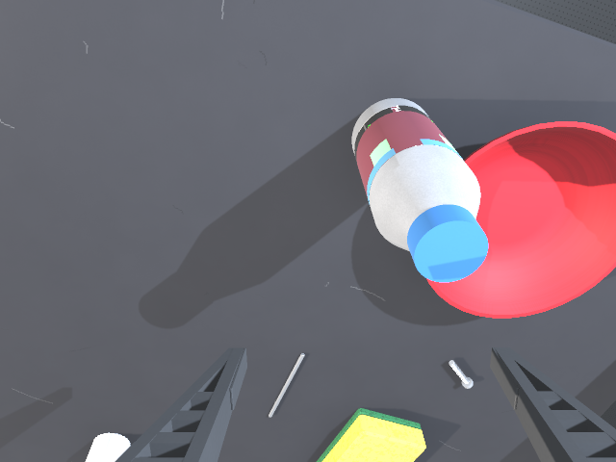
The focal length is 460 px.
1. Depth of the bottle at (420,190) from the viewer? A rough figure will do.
roughly 19 cm
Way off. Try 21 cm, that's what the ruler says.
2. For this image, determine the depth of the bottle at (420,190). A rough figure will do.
21 cm
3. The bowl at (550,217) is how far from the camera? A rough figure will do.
roughly 35 cm
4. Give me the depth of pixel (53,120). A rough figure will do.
roughly 30 cm
